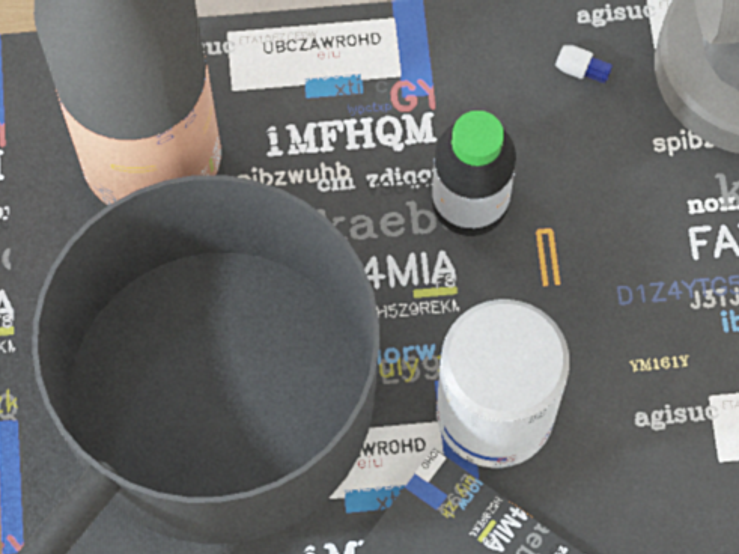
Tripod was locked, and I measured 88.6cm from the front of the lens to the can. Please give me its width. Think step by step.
Depth ≈ 88.6 cm (given)
Edges: (439, 377), (562, 389)
Size in the image = √((562 - 439)² + (389 - 377)²) = 124 px
Focal length ≈ 2030 px
Real size = depth · size in the image / focal length = 88.6 · 124 / 2030 = 5.4 cm
